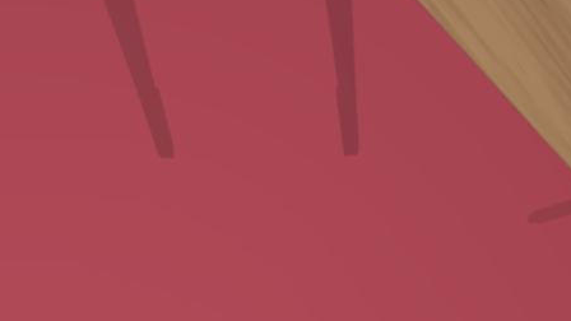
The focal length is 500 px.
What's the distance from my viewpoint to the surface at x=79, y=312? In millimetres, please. 232 millimetres
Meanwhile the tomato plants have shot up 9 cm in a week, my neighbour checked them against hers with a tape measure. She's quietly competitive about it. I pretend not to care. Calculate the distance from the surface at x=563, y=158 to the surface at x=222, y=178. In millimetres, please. 156 millimetres
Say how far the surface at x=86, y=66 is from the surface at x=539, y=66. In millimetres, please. 200 millimetres
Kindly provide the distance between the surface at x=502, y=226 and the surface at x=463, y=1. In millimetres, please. 103 millimetres
